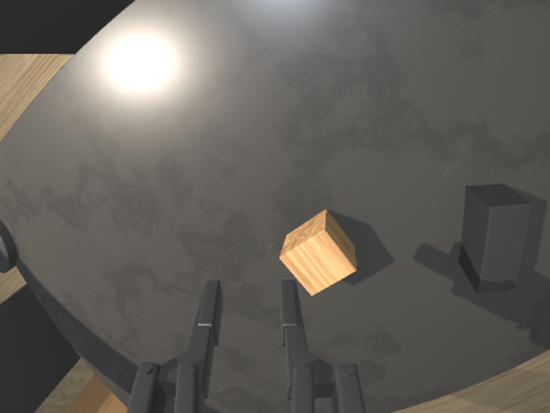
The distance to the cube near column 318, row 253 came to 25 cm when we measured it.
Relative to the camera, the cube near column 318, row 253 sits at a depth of 25 cm.
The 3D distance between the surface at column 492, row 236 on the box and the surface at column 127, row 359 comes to 47.8 cm.
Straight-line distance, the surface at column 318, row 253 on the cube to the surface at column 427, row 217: 10.6 cm.
